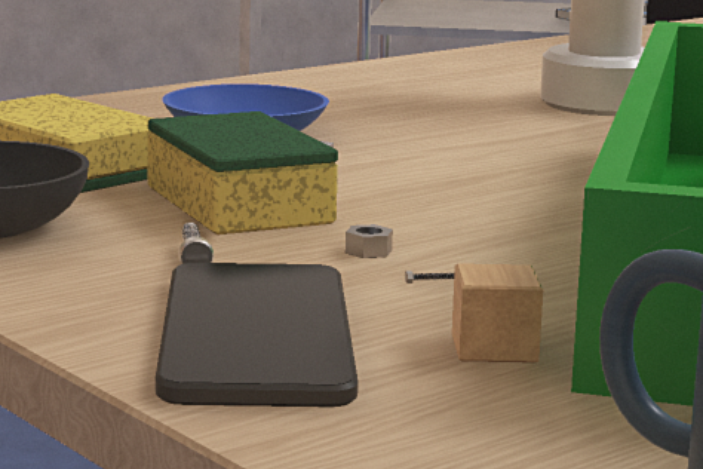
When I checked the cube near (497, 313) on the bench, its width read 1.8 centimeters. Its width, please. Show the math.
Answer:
True size = 1.8 cm (from the question)
Answer: 1.8 cm
